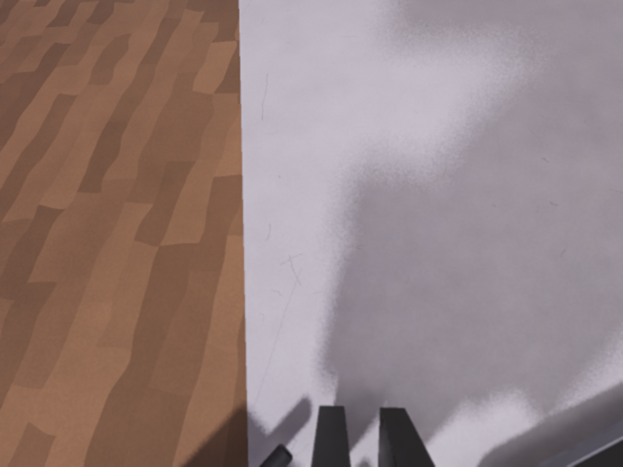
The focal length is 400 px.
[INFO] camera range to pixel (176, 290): 0.118 metres
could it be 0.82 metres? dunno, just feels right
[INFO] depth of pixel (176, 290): 0.118 metres
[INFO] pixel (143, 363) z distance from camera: 0.108 metres
